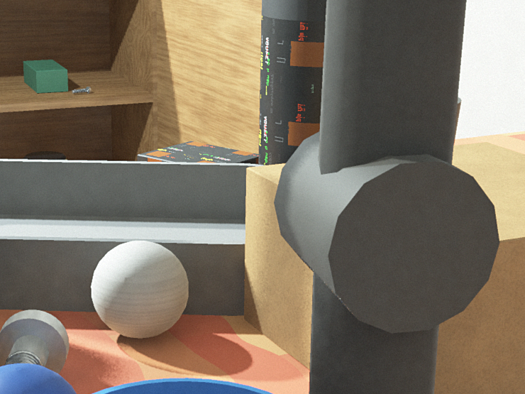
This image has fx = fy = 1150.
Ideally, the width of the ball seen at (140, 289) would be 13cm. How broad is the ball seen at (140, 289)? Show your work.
Depth: about 65.8 cm
Edge pixels: (91, 289), (188, 289)
Apparent span = 188 - 91 = 97 px
Real span = depth * apparent span / focal length = 65.8 * 97 / 1150 = 5.6 cm
